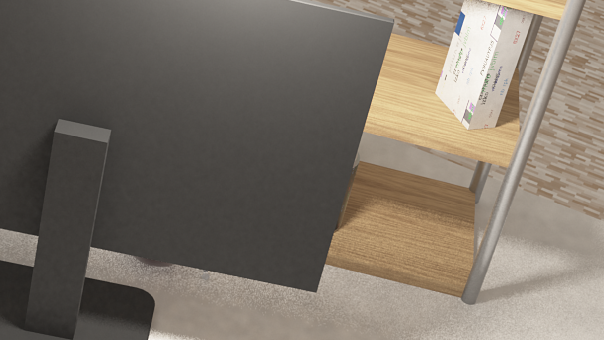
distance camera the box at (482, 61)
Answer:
Roughly 1.79 m from the viewpoint.
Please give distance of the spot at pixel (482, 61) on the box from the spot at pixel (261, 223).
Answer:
About 0.36 m.
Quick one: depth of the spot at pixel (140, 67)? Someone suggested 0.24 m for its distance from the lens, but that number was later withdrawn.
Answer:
1.52 m or so.
